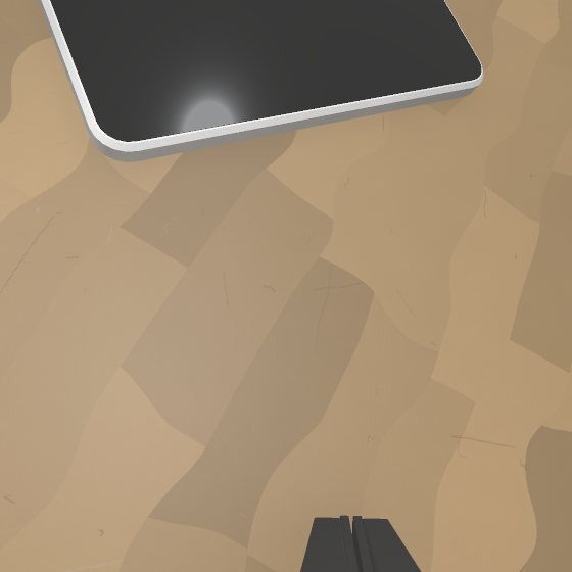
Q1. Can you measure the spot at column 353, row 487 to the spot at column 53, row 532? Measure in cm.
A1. 7 centimetres

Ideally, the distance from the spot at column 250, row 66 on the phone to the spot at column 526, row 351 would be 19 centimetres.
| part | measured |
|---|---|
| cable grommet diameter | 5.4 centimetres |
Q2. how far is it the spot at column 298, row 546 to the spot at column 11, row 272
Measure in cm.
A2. 9.5 centimetres

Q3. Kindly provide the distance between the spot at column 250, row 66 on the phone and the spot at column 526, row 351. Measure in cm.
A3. 12.4 centimetres

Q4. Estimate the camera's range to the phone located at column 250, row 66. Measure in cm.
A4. 15 centimetres

